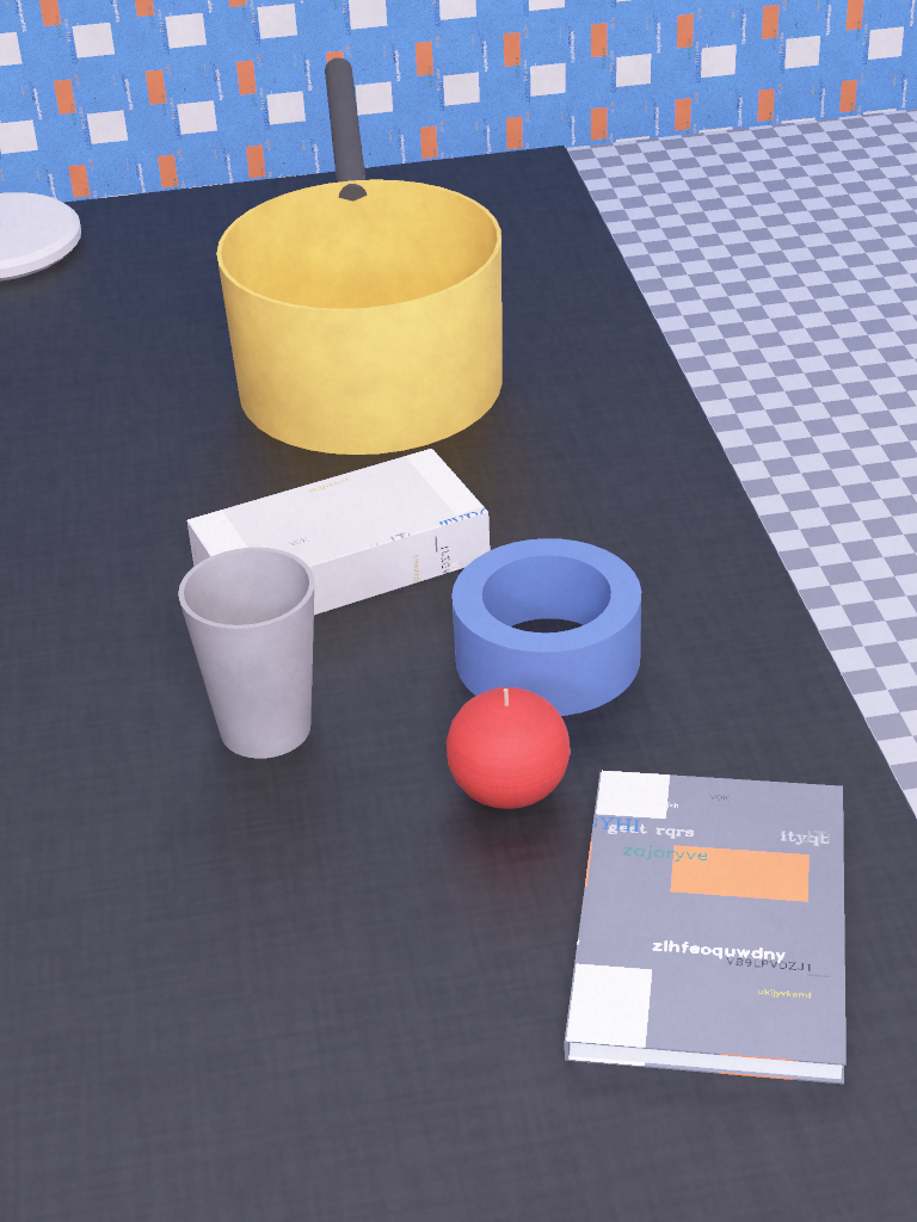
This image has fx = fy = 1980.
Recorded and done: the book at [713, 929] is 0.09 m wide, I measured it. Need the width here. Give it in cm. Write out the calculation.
Real span ≈ 9.0 cm (your figure)
Answer: 9.0 cm
